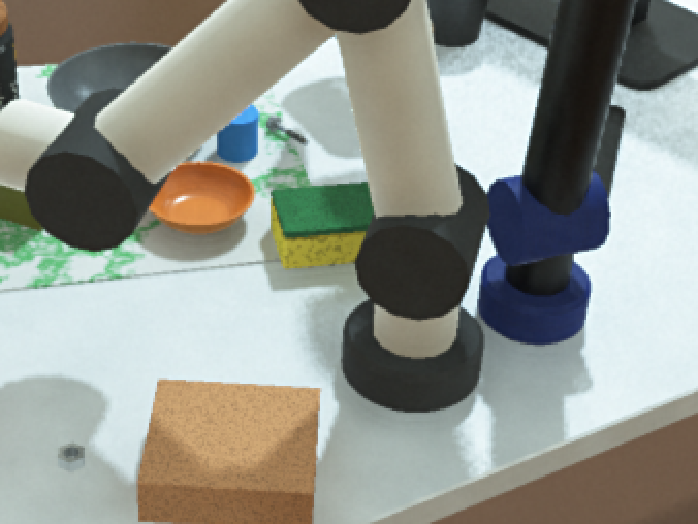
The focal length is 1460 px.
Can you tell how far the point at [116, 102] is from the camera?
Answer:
Depth: 91.2 centimeters.
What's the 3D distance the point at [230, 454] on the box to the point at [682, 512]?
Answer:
Straight line: 129.3 centimeters.
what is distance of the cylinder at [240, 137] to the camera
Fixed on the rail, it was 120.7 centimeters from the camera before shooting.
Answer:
Depth: 120.7 centimeters.
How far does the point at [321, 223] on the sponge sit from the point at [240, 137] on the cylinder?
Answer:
Straight line: 15 centimeters.
